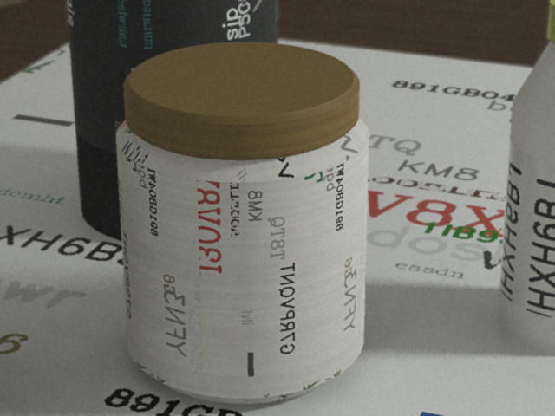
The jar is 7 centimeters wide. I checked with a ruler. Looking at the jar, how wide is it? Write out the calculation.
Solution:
Actual size = 7.0 cm (from the question)
There's nothing to calculate: the width is 7.0 cm.
